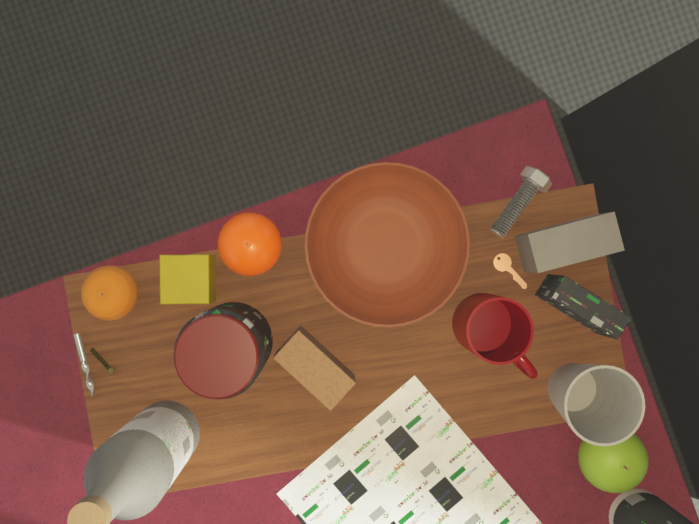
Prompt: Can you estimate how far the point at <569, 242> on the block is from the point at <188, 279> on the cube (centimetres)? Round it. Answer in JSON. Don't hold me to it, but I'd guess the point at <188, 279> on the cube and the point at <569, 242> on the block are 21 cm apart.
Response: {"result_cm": 41}

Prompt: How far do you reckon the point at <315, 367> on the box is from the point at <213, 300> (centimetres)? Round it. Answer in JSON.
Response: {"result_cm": 14}

